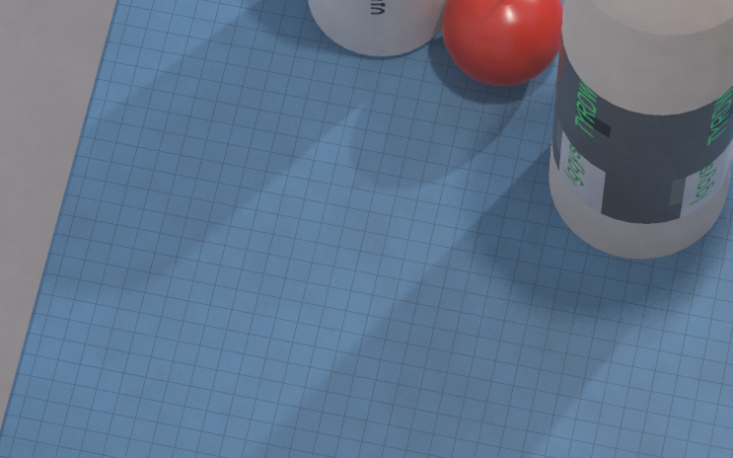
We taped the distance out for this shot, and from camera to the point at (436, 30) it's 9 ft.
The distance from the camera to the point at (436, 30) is 9 ft.
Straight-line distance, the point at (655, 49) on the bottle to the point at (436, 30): 1 ft.
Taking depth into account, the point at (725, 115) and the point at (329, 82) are 1 ft apart.
